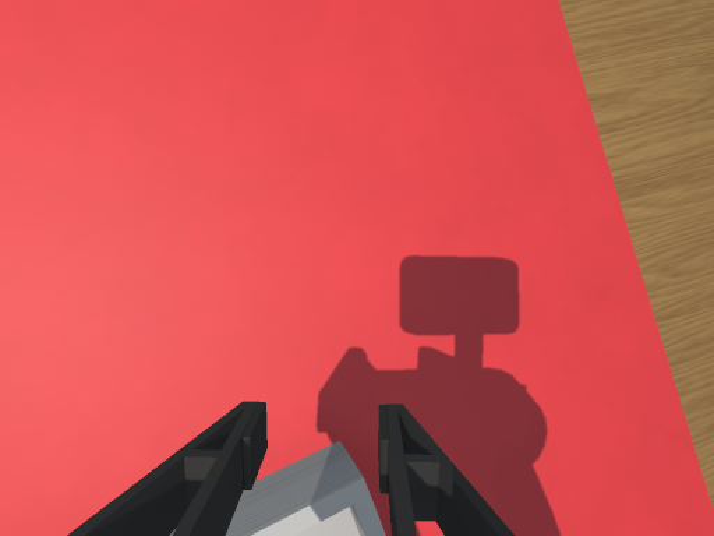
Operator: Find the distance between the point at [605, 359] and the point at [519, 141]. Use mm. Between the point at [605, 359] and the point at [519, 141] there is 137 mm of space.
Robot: A straight line from the point at [605, 359] to the point at [519, 141] would be 137 mm long.
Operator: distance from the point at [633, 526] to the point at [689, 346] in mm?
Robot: The segment joining the point at [633, 526] and the point at [689, 346] has a length of 931 mm.
